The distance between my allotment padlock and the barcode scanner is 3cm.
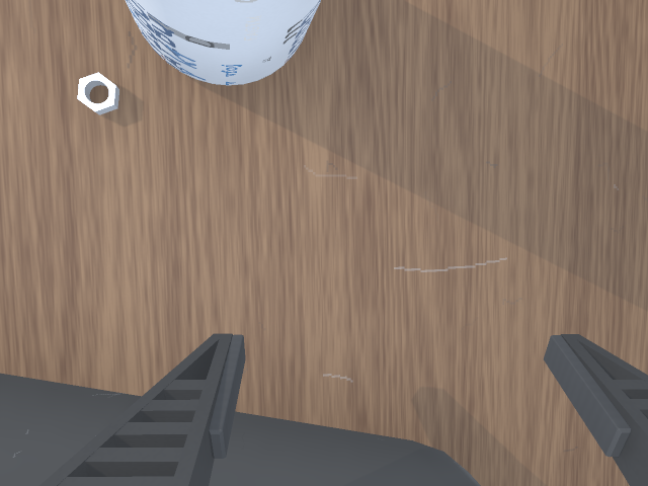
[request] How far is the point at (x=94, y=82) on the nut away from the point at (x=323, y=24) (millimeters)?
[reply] around 72 mm
